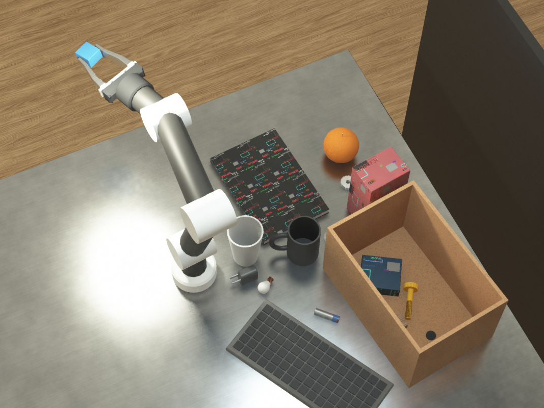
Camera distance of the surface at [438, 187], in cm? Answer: 300cm
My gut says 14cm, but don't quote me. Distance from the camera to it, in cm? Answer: 300cm
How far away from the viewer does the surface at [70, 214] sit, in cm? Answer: 241cm
